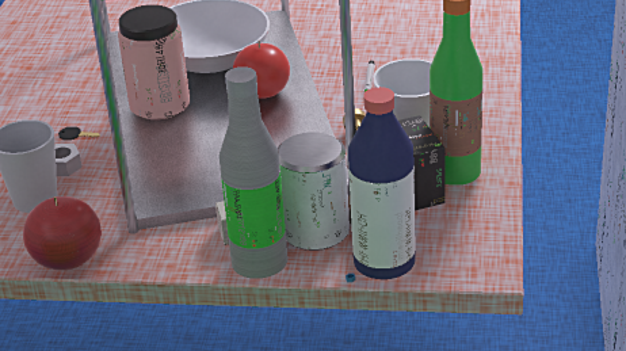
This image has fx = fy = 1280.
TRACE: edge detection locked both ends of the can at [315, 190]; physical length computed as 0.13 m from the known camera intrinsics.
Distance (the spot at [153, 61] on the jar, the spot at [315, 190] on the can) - 0.33 m
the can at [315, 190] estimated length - 0.13 m
